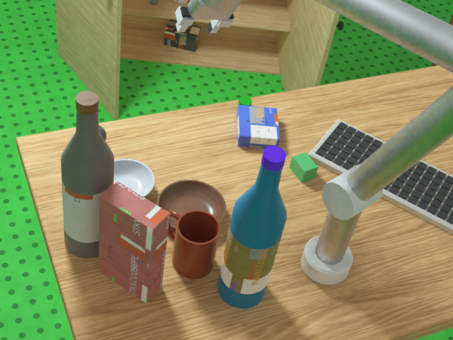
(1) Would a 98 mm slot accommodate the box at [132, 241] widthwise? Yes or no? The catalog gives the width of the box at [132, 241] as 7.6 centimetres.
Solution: Yes.
